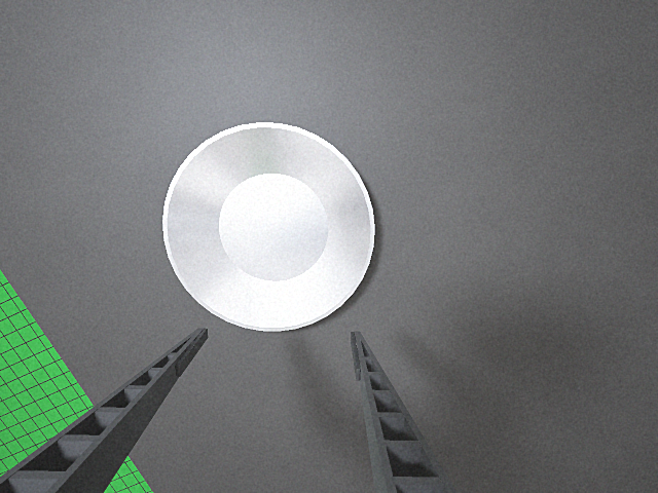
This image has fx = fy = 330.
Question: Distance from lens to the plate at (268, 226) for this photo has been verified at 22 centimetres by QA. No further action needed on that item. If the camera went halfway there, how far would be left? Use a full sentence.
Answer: That would be 11 centimetres.

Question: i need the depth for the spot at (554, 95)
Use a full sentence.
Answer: Seen from the camera, the spot at (554, 95) lies at a depth of 20.9 centimetres.

